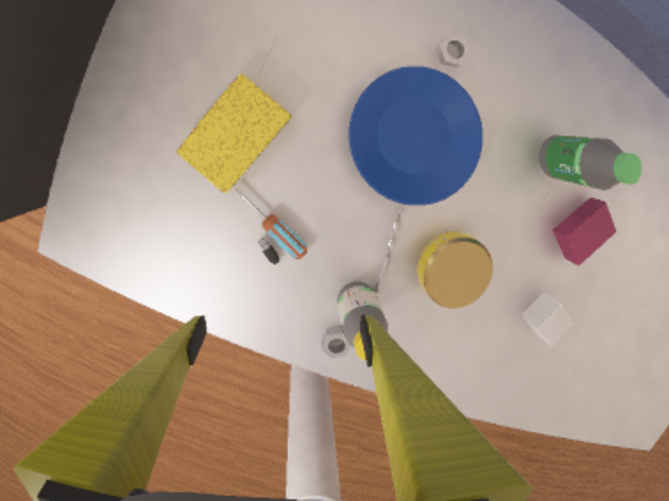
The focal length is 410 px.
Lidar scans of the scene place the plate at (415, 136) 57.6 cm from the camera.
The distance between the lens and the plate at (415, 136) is 57.6 cm.
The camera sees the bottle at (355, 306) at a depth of 55.6 cm.
